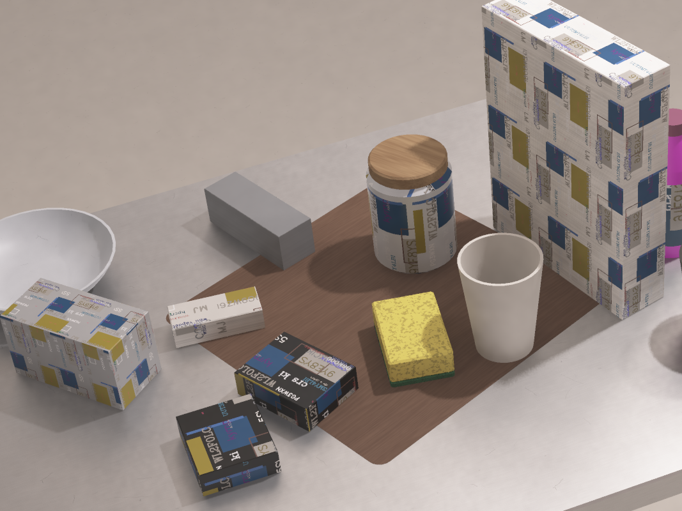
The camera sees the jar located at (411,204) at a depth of 1.58 meters.
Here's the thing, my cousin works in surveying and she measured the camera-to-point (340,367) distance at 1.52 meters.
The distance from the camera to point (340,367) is 1.52 meters.
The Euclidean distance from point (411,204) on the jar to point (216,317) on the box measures 0.23 meters.
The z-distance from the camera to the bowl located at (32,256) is 1.75 meters.
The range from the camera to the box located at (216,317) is 1.61 meters.
